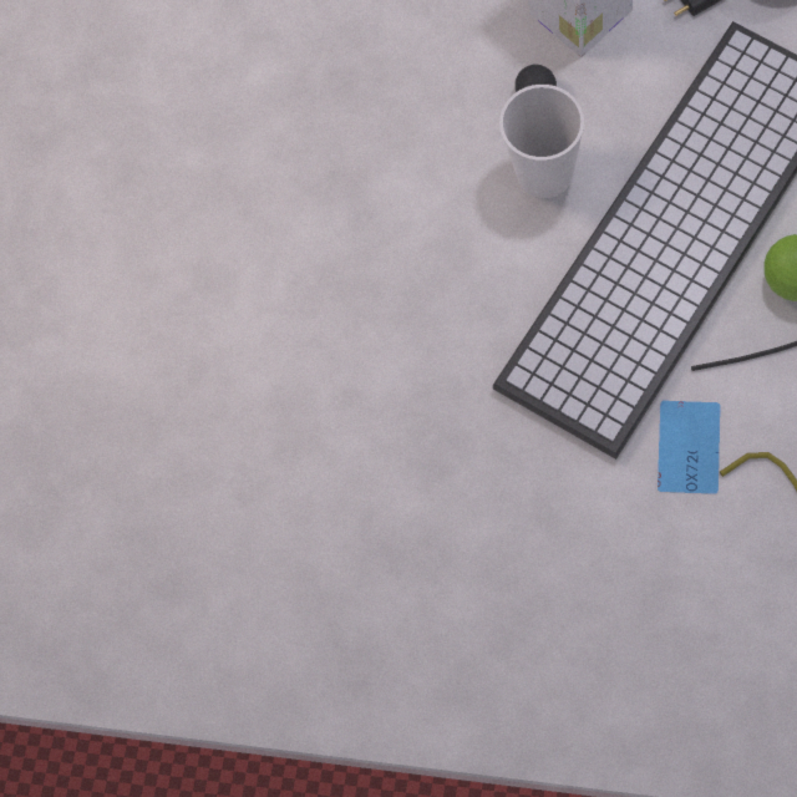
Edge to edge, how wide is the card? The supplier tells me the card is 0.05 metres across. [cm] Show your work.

True span = 5.0 cm (as stated)
No estimate is needed, so the answer is 5.0 cm.
